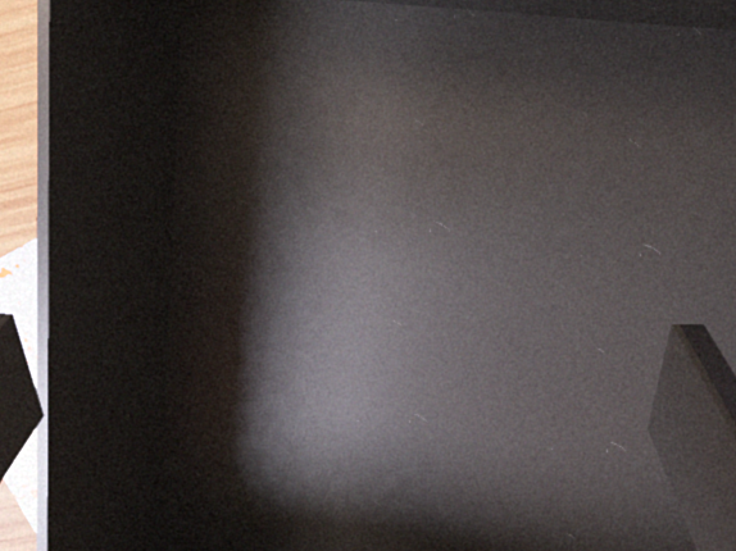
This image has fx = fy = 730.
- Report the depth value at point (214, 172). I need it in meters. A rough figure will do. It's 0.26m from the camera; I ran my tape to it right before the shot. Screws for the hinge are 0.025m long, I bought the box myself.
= 0.26
